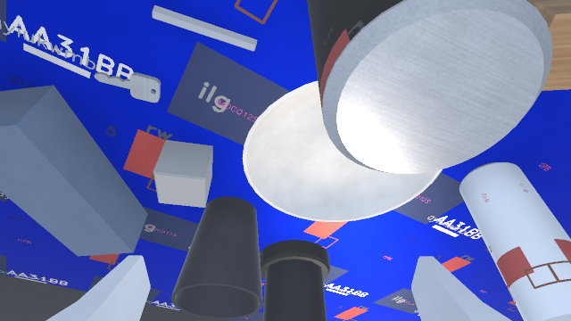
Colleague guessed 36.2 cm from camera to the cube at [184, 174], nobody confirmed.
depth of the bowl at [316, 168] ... 28.6 cm
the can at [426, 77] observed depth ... 8.8 cm
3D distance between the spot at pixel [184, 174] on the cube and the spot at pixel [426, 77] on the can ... 19.7 cm
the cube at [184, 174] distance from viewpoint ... 24.3 cm
